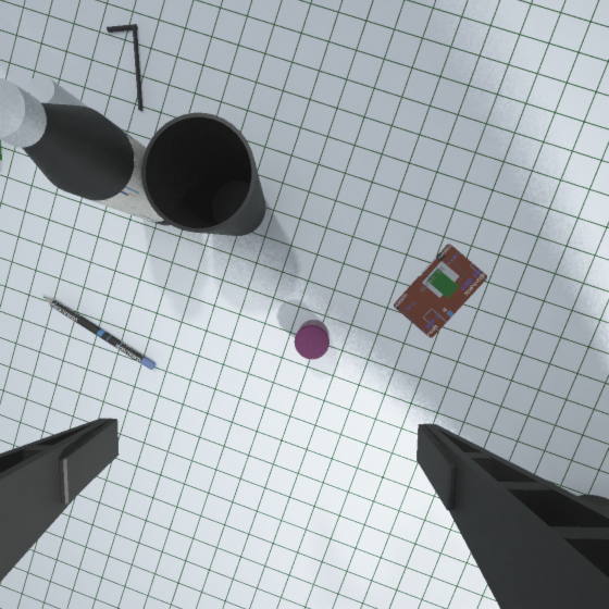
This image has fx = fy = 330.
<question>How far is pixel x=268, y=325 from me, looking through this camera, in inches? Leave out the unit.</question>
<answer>13.9</answer>
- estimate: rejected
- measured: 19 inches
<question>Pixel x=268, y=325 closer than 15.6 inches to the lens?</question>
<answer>No.</answer>
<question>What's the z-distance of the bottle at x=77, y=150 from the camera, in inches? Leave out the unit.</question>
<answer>10.9</answer>
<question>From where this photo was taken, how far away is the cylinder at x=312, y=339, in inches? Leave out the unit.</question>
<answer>16.4</answer>
